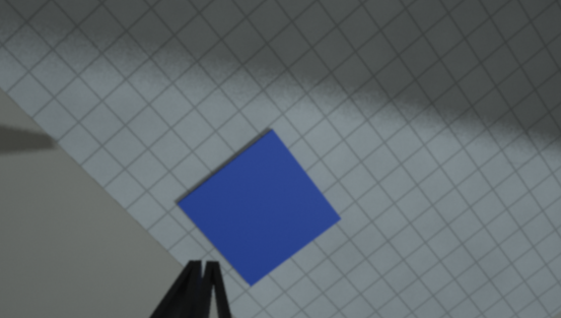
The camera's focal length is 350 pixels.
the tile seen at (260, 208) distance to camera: 6 inches
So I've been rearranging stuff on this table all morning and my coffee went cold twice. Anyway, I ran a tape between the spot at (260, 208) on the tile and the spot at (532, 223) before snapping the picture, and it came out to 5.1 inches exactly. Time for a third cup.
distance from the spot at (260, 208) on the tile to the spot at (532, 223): 5.1 inches
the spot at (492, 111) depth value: 6.4 inches
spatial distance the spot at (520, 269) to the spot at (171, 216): 6.6 inches
